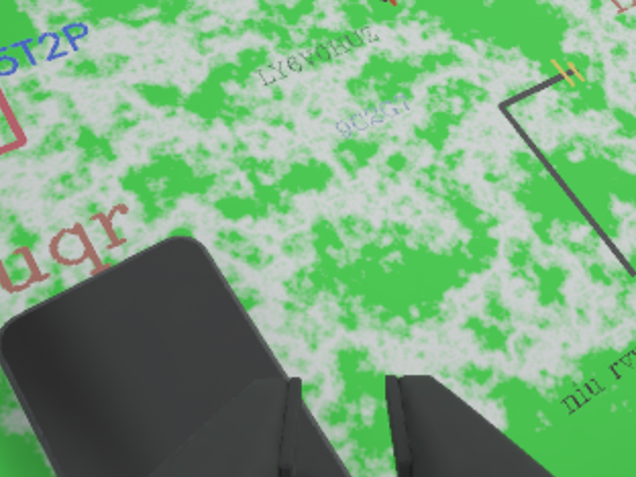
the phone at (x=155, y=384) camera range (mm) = 213
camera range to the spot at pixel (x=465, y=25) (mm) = 299
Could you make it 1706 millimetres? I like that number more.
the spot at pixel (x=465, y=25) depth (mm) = 299
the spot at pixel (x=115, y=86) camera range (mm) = 262
